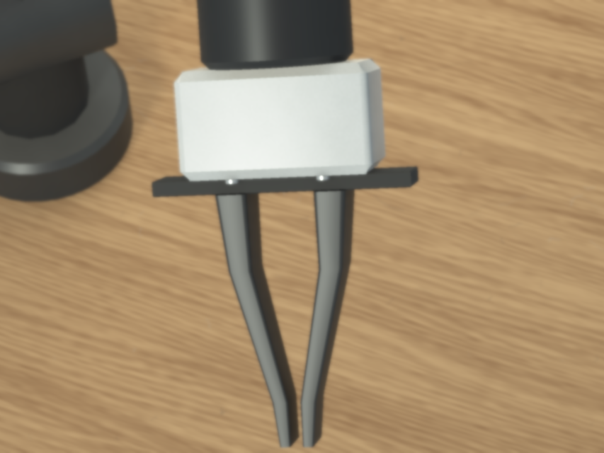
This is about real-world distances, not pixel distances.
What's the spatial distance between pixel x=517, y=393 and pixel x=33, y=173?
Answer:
30.3cm
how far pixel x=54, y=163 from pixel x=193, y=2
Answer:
17.4cm
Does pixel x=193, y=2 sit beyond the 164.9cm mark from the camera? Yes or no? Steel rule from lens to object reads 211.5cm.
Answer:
yes
